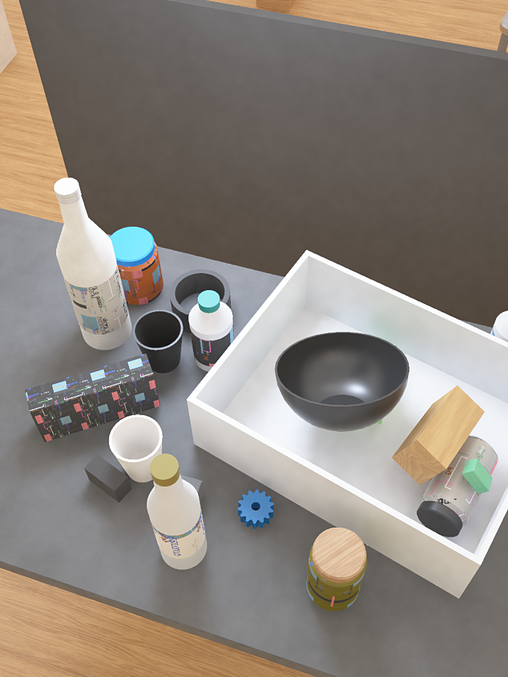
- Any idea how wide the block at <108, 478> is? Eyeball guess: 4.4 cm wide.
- Around 3.4 cm.
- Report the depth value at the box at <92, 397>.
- Around 105 cm.
